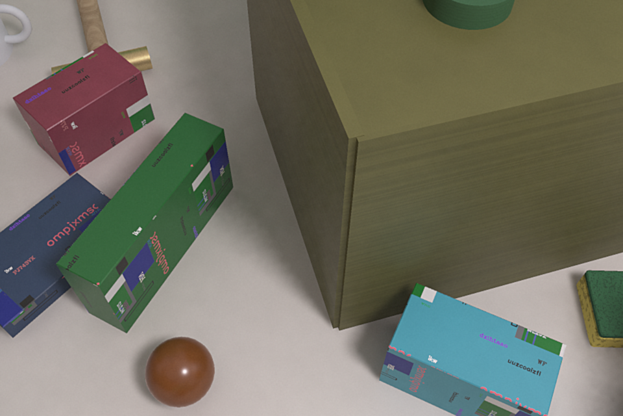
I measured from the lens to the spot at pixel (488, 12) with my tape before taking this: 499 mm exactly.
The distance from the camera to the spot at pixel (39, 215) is 770 mm.
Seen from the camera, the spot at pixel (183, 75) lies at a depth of 946 mm.
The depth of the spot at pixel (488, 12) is 499 mm.
